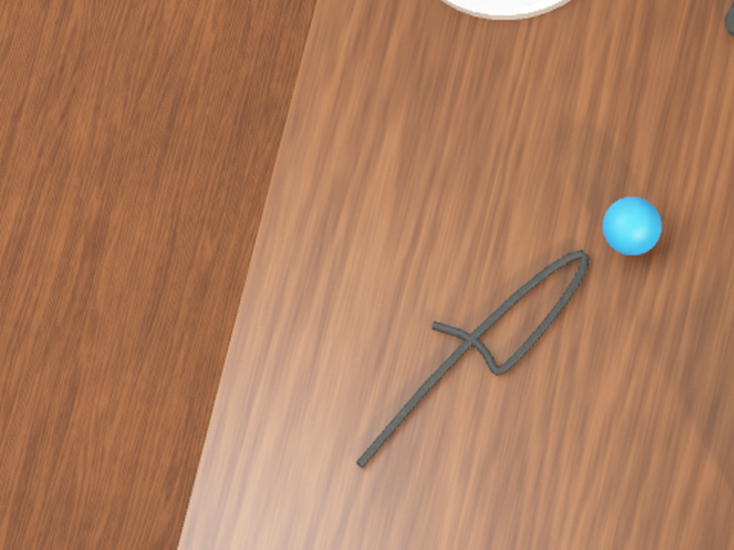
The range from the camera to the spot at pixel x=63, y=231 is 5.2 meters.
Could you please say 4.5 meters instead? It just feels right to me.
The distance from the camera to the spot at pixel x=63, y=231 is 5.2 meters.
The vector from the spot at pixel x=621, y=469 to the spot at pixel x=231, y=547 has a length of 0.3 meters.
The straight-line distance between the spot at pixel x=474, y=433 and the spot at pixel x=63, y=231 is 0.9 meters.
